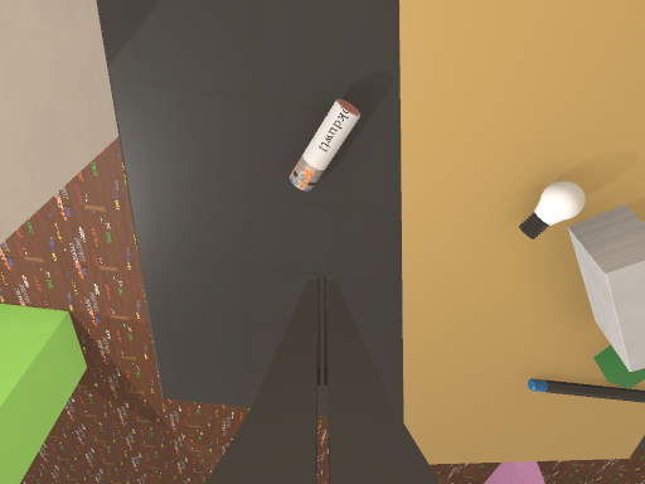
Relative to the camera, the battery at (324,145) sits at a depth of 208 millimeters.
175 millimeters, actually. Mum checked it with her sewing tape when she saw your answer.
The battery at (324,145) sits 175 millimeters from the camera.
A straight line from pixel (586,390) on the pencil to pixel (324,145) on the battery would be 253 millimeters long.
